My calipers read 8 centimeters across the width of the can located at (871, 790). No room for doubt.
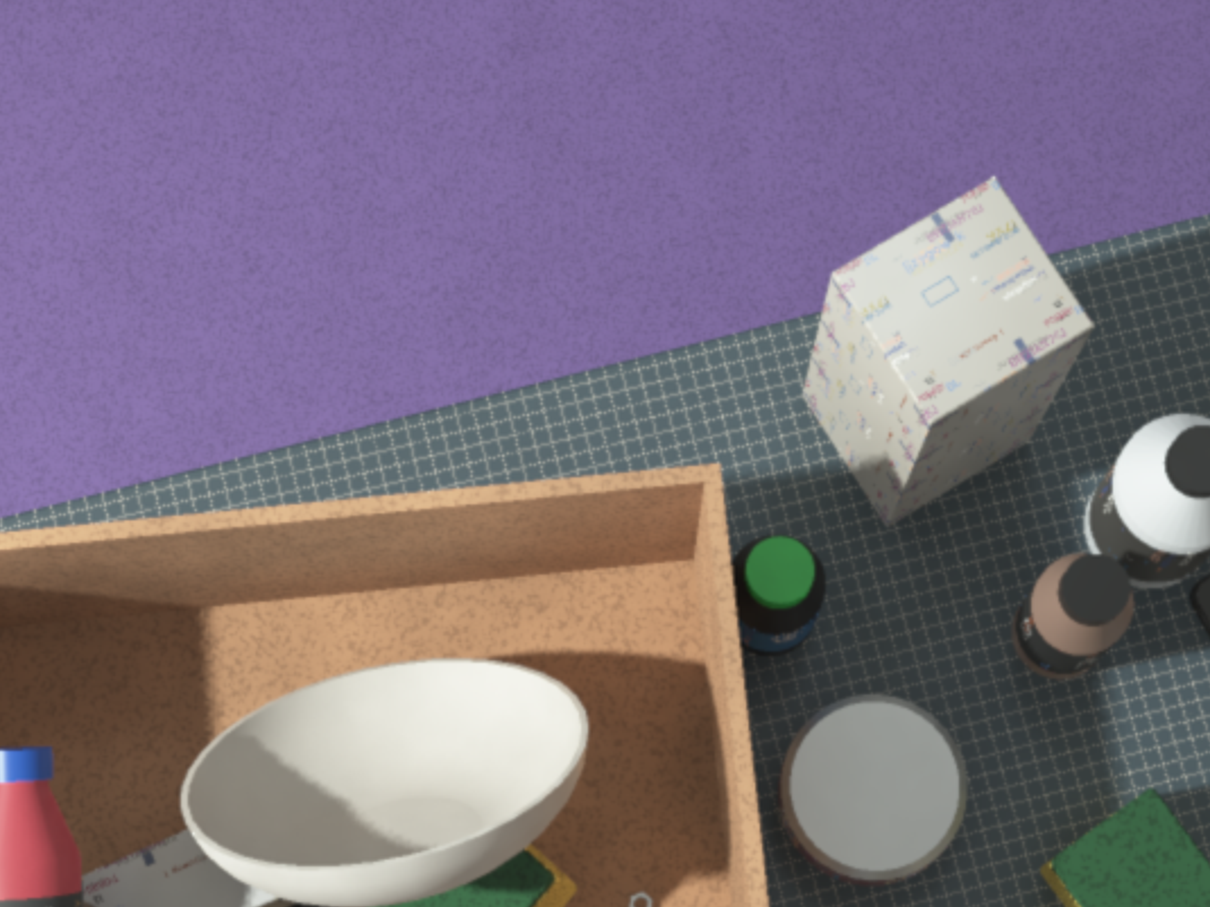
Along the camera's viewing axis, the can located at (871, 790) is 130 centimeters out.
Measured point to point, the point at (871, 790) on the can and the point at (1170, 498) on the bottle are 18 centimeters apart.
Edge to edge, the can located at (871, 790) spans 8 centimeters.
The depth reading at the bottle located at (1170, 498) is 125 centimeters.
